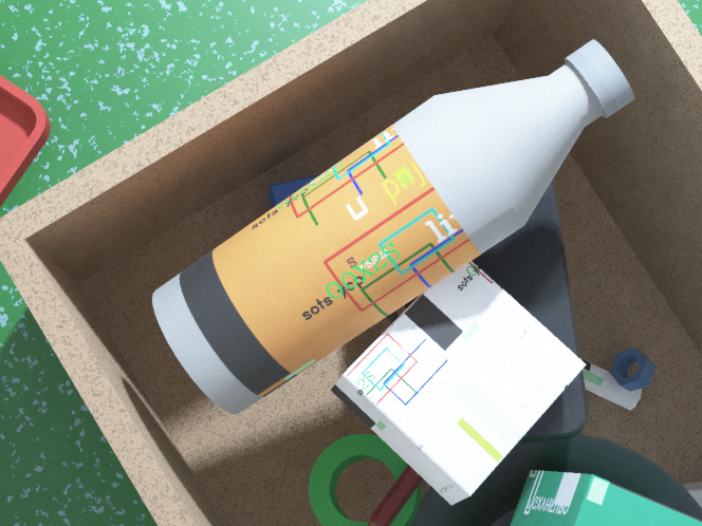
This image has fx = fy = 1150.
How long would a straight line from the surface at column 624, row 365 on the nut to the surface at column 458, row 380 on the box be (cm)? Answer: 17.7
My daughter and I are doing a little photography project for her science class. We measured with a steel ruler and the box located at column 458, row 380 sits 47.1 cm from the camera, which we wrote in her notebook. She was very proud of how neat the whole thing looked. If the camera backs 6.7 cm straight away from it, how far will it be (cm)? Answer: 53.8
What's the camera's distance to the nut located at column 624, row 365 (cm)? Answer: 61
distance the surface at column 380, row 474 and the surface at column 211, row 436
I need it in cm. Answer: 9.1
